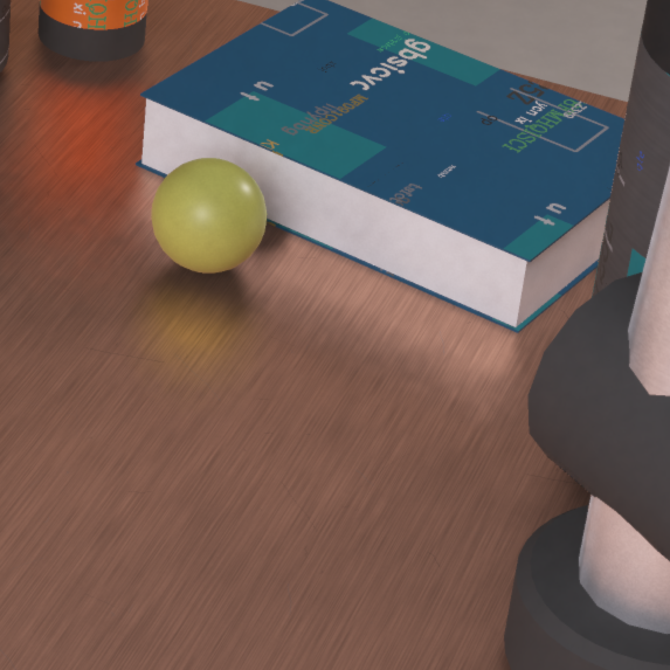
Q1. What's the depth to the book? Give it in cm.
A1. 106.2 centimeters

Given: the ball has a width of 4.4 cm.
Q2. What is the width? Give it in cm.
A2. 4.4 centimeters

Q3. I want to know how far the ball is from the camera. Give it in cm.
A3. 105.6 centimeters

